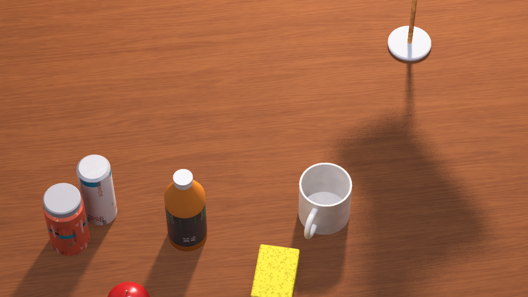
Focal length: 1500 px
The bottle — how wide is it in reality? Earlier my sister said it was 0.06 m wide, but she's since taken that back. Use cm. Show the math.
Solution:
Distance from the camera ≈ 233.0 cm
Opposite edges: (165, 212), (205, 208)
Size in the image = √((205 - 165)² + (212 - 208)²) = 40 px
Actual size = distance from the camera · size in the image / focal length = 233.0 · 40 / 1500 = 6.2 cm
